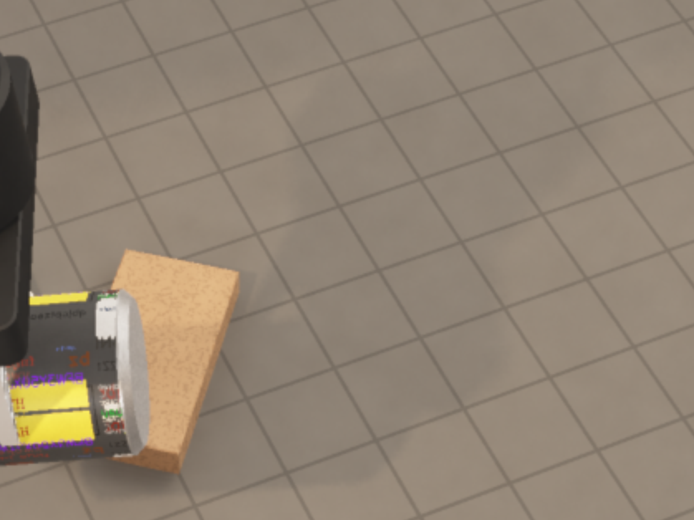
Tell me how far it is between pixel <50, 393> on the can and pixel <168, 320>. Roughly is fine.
About 27 centimeters
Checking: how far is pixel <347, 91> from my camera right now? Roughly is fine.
About 135 centimeters
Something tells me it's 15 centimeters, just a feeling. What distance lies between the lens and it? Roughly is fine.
About 135 centimeters
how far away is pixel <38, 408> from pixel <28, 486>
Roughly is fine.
About 23 centimeters
